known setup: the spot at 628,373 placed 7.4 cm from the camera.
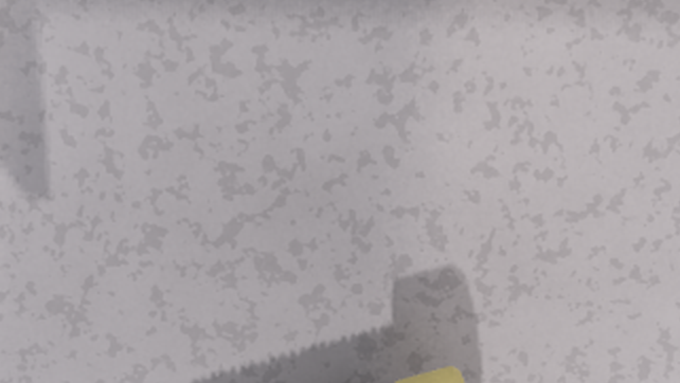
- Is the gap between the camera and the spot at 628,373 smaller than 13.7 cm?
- Yep
